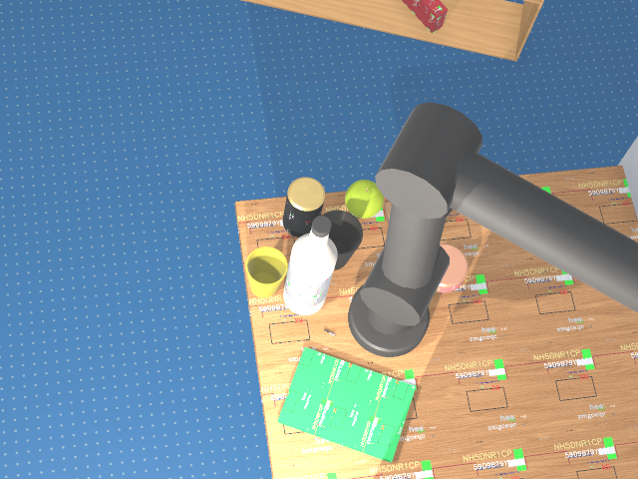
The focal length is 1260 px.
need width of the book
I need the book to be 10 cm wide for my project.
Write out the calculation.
Distance from the camera ~ 215.6 cm
Endpoints: (334, 442), (361, 367)
Size in the image = sqrt((361 - 334)**2 + (442 - 367)**2) = 80 px
Real size = distance from the camera * size in the image / focal length = 215.6 * 80 / 1260 = 13.7 cm
